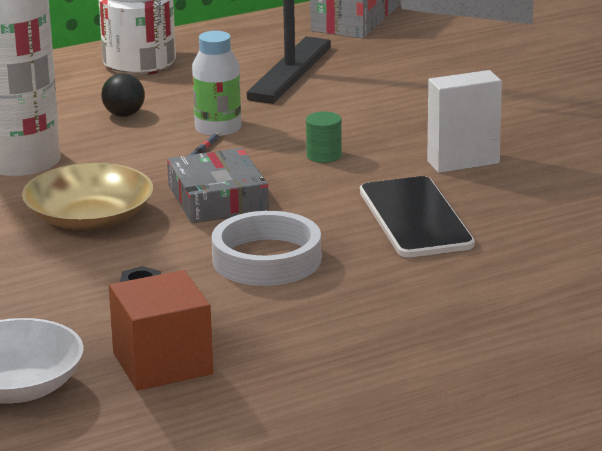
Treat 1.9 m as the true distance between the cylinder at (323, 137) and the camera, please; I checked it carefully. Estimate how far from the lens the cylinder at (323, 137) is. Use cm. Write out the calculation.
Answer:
Depth ≈ 190.0 cm (as stated)
So the depth is 190.0 cm.
